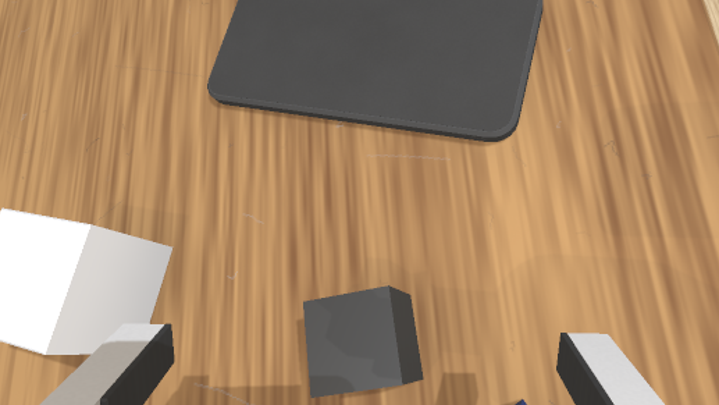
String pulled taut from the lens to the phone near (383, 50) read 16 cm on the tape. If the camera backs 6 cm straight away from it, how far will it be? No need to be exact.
Going by the figure you gave, it's 22 cm.
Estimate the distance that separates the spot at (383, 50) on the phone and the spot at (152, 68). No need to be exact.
10 cm
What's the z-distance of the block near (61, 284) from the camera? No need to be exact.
14 cm from the camera.
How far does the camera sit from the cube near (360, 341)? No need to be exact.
The depth is 12 cm.
